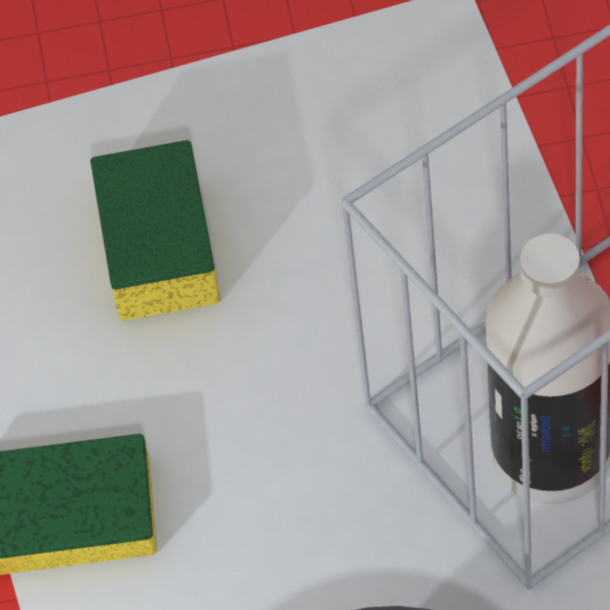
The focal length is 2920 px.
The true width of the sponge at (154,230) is 0.06 metres.
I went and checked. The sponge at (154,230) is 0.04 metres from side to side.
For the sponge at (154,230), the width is 0.04 metres.
